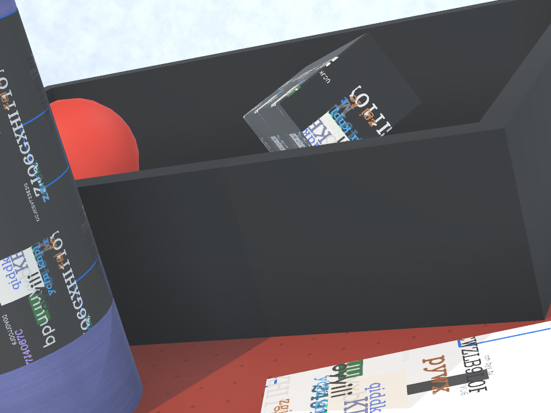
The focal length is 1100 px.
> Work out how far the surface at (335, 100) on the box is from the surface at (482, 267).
Approximately 105 millimeters.
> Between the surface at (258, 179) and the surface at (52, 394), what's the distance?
About 112 millimeters apart.
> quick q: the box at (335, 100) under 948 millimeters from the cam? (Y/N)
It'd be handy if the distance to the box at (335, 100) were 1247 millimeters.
Y
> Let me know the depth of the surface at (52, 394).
The depth is 393 millimeters.
